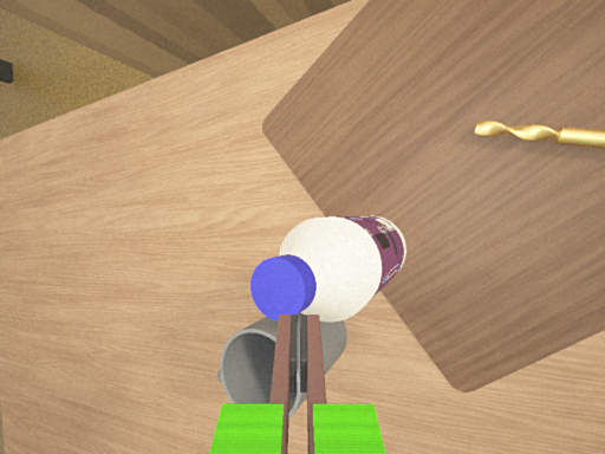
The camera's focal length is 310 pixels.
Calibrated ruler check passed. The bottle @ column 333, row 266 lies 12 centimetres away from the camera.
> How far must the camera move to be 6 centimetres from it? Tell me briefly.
That comes to 6 centimetres.
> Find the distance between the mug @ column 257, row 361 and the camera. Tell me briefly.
The camera is 22 centimetres from the mug @ column 257, row 361.
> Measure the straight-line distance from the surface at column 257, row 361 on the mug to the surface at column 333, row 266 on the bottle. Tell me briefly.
It comes to 13.4 centimetres.
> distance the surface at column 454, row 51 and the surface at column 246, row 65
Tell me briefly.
Straight line: 16.2 centimetres.
